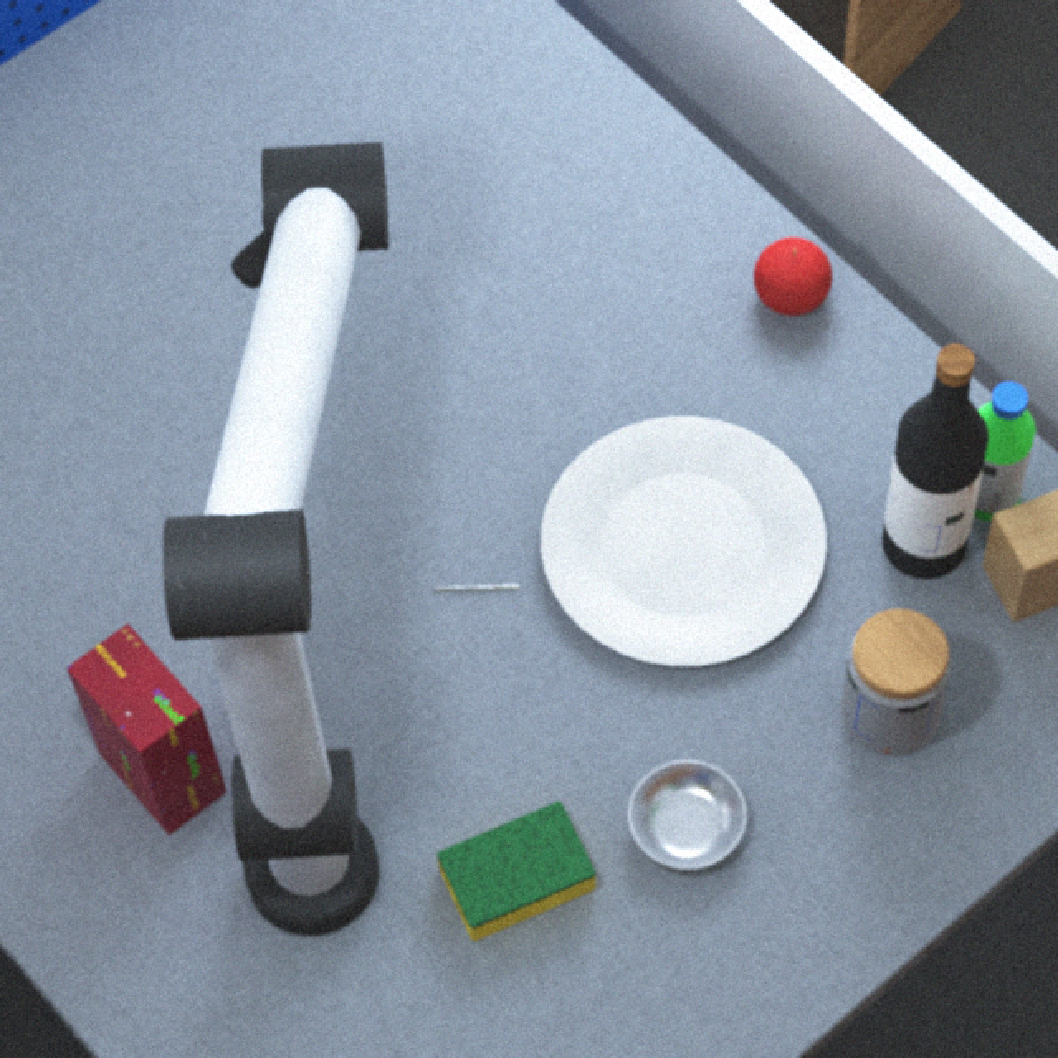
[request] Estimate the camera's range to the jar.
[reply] I'd estimate 2.4 m.
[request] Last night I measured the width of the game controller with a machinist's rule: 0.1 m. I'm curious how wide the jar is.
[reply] Around 0.08 m, I'd say.
